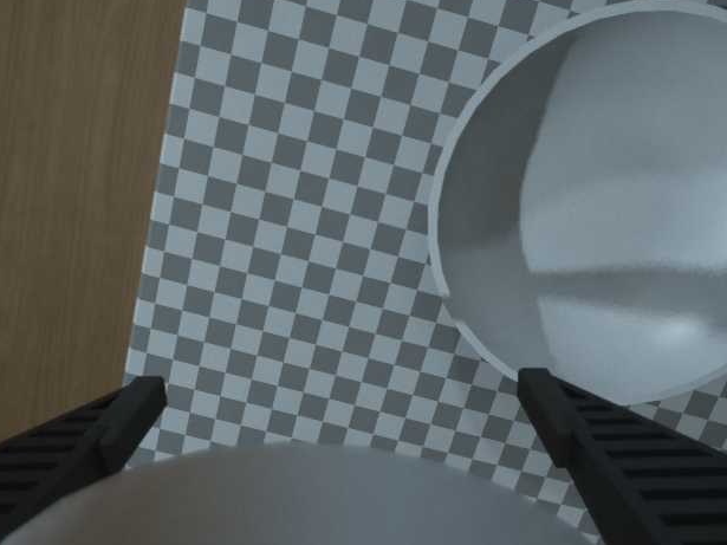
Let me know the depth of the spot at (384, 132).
186 millimetres
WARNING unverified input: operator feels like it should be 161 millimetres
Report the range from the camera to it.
186 millimetres
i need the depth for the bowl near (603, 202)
186 millimetres
